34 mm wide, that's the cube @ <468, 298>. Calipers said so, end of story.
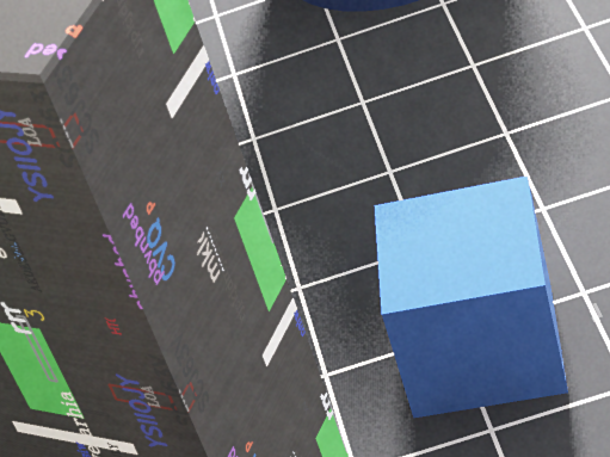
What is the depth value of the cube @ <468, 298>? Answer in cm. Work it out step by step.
True size = 3.4 cm (your figure)
Edges: (383, 312), (550, 284)
Apparent size = sqrt((550 - 383)^2 + (312 - 284)^2) = 169 px
Focal length: about 1760 px
Depth = focal length * true size / apparent size = 1760 * 3.4 / 169 = 35.4 cm
